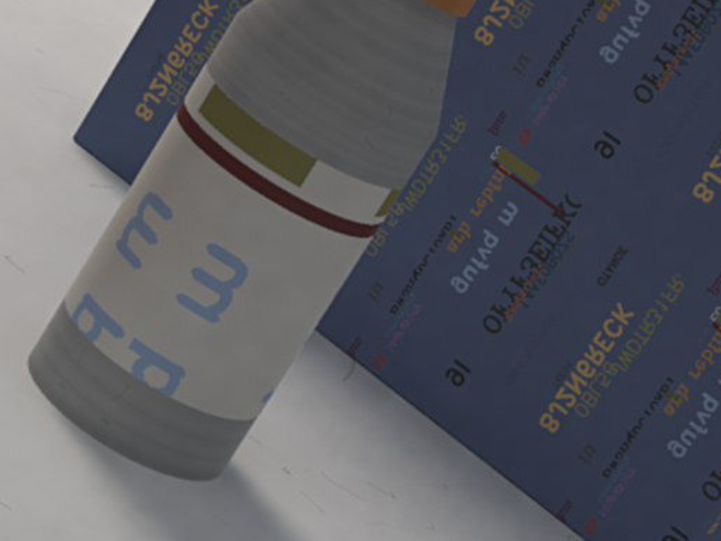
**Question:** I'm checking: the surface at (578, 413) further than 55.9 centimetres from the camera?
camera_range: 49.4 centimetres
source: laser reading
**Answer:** no

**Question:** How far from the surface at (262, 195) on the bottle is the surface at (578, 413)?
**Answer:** A straight line from the surface at (262, 195) on the bottle to the surface at (578, 413) would be 12.2 centimetres long.

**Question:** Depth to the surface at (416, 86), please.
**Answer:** Relative to the camera, the surface at (416, 86) sits at a depth of 39.3 centimetres.

